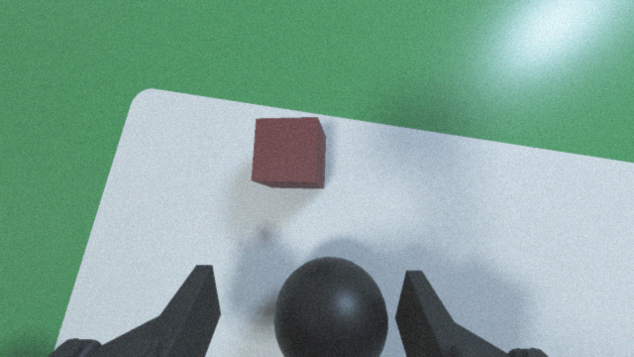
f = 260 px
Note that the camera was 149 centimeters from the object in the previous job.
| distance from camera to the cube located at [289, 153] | 10 centimeters. |
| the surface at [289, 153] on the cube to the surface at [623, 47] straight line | 15 centimeters. |
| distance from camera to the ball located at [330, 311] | 8 centimeters. |
